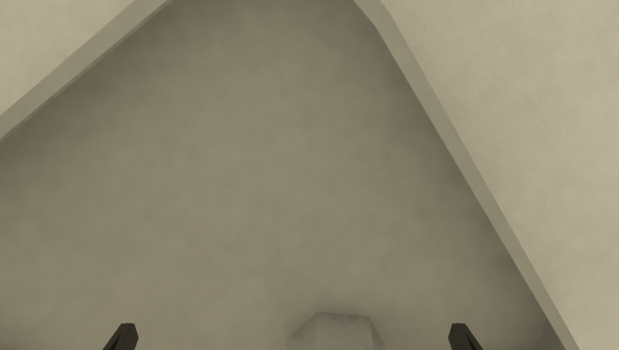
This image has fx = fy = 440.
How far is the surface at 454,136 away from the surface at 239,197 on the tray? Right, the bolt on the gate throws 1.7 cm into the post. Going straight from the surface at 239,197 on the tray to the surface at 454,136 covers 6 cm.
